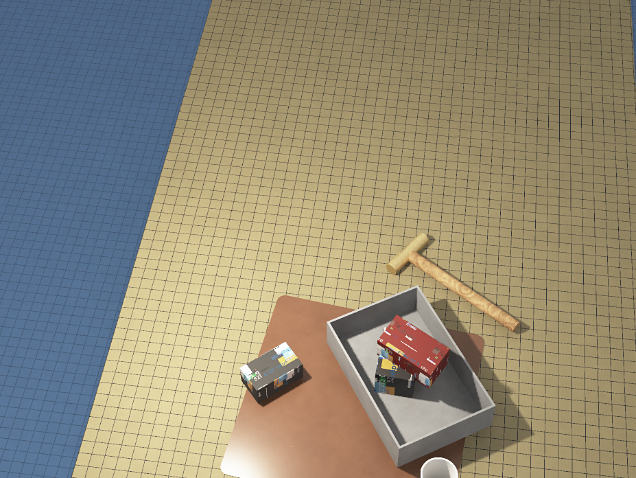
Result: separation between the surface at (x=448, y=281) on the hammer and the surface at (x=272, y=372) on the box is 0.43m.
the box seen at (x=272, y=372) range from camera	2.12m
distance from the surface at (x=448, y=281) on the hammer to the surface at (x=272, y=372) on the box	0.43m
